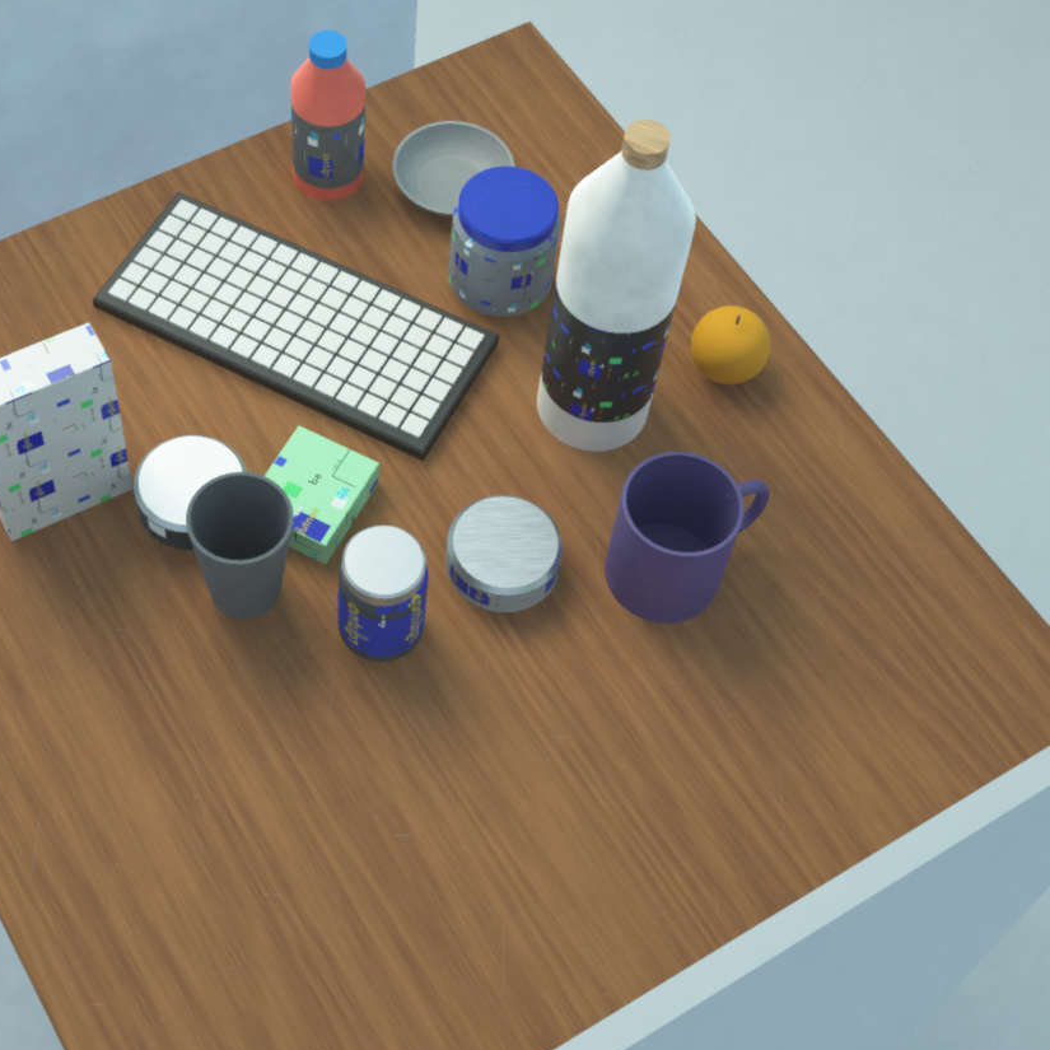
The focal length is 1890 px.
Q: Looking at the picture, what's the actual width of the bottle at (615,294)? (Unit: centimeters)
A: 8
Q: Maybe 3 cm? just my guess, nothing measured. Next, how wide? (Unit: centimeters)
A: 8
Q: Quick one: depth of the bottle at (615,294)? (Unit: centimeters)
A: 130
